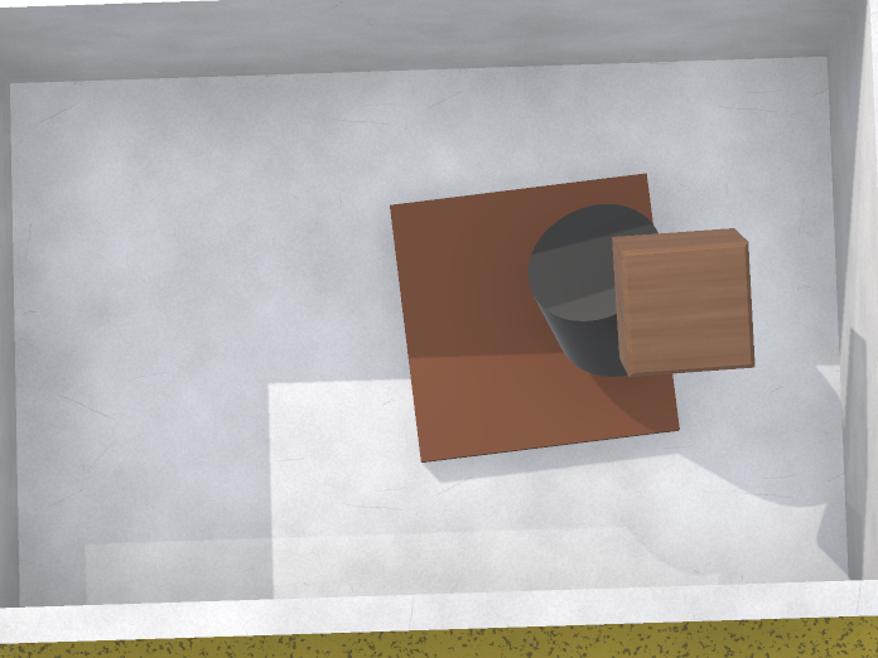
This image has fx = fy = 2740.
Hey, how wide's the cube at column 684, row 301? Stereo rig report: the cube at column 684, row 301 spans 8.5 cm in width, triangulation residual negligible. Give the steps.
True span ≈ 8.5 cm (as stated)
Answer: 8.5 cm
